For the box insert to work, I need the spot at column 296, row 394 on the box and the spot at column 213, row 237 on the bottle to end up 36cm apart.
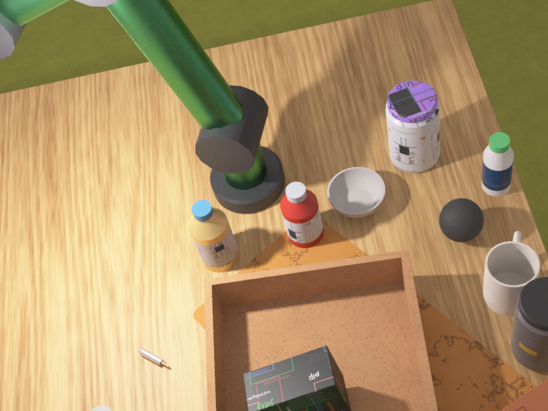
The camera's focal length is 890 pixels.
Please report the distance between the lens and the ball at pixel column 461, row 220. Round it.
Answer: 130cm
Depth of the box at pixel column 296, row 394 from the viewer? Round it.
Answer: 115cm
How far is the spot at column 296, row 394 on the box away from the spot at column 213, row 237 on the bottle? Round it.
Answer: 28cm
